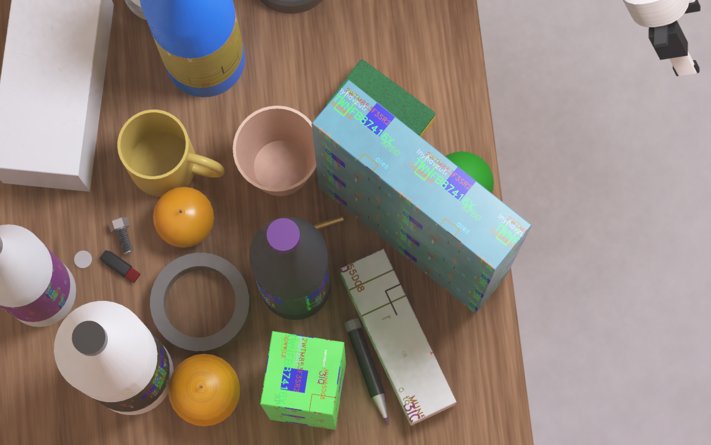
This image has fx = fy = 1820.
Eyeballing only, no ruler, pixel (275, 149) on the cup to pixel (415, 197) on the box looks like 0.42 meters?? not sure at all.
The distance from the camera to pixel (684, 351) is 2.64 meters.
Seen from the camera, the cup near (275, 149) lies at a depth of 1.97 meters.
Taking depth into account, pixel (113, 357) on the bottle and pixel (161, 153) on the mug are 0.37 meters apart.
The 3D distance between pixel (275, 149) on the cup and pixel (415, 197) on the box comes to 0.34 meters.
